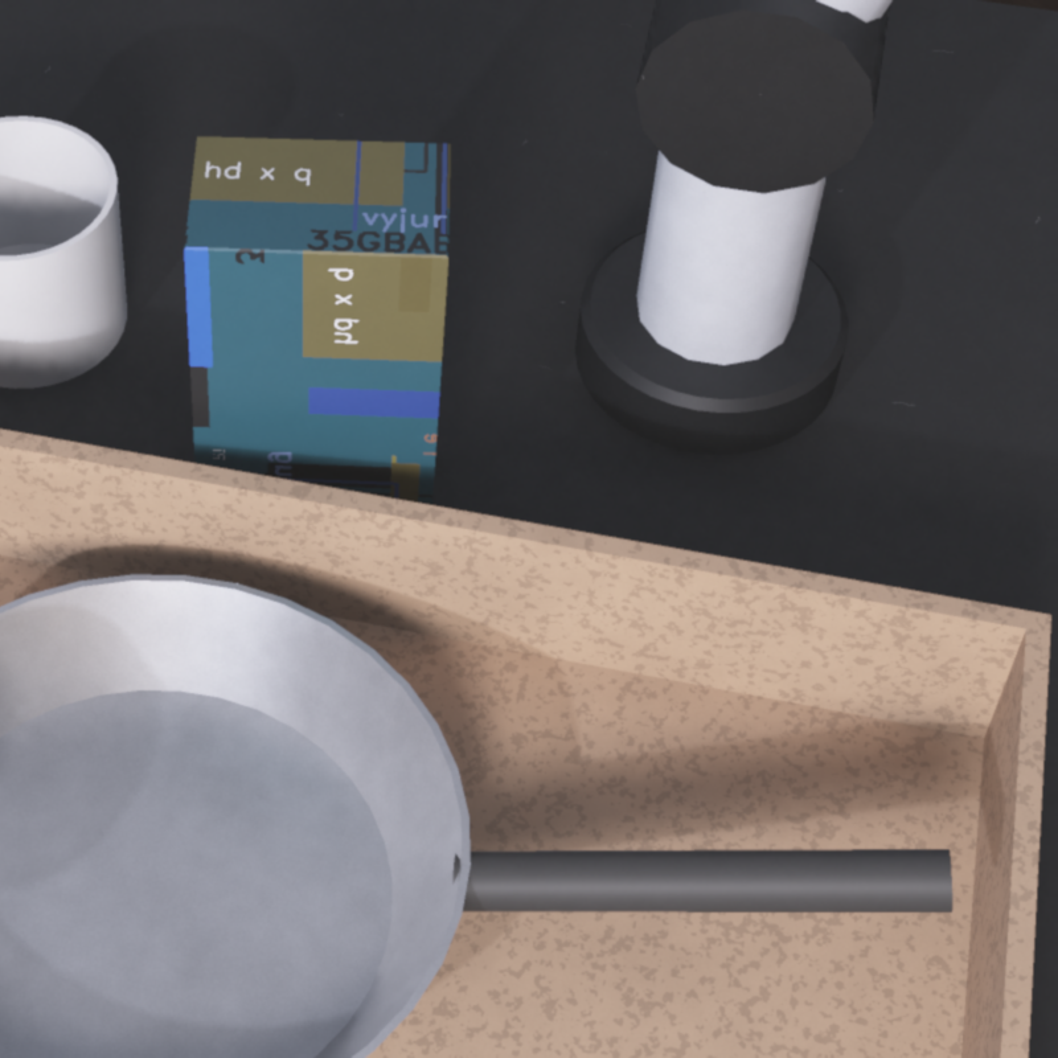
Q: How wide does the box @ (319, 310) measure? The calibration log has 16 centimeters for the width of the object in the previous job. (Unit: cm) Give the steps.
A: Depth ≈ 92.5 cm
Edge pixels: (188, 315), (443, 324)
Size in the image = √((443 − 188)² + (324 − 315)²) = 255 px
Focal length ≈ 2450 px
Real size = depth × size in the image ÷ focal length = 92.5 × 255 ÷ 2450 = 9.6 cm
